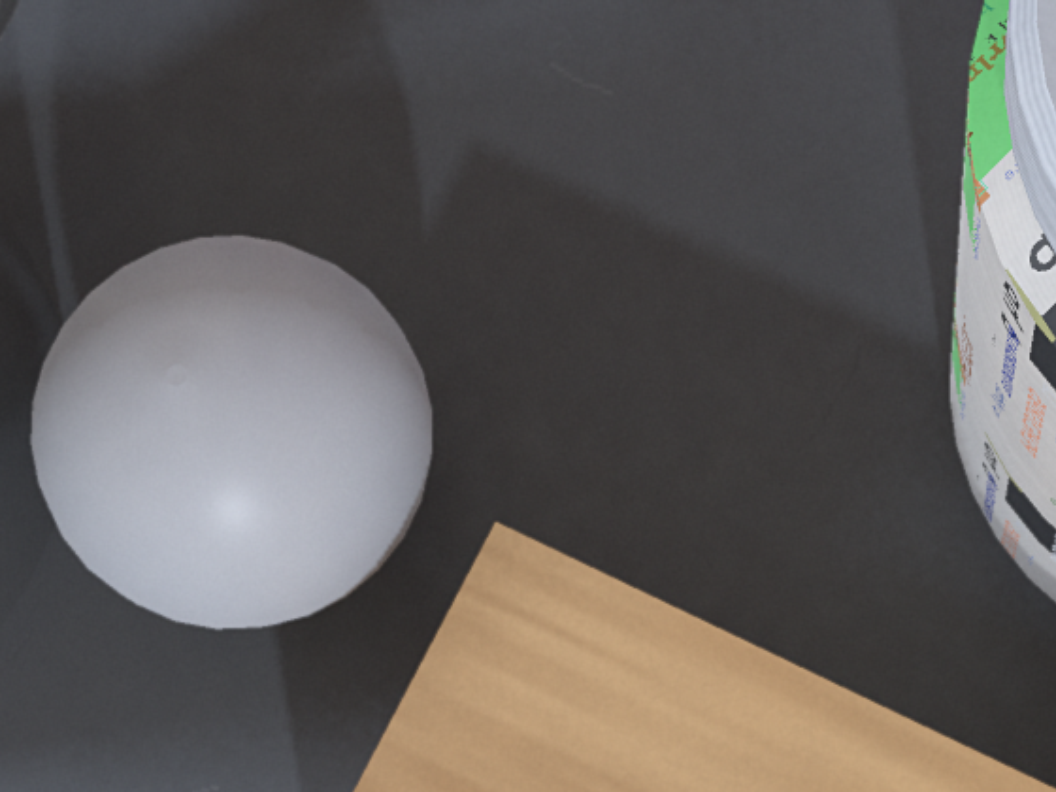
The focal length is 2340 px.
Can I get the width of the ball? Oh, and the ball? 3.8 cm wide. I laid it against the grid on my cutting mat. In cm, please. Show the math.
Physical size ≈ 3.8 cm (given)
So the width is 3.8 cm.
